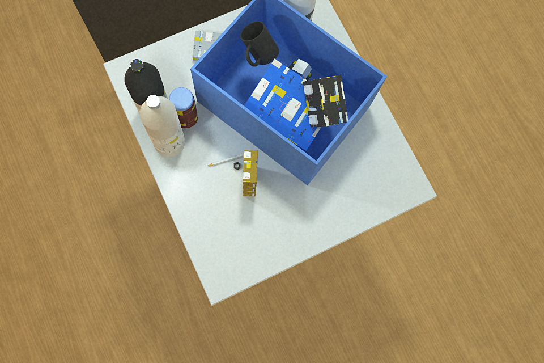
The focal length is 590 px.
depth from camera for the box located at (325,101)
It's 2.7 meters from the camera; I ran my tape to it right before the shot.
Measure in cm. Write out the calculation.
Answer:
Depth ≈ 270.0 cm (given)
No estimate is needed, so the answer is 270.0 cm.
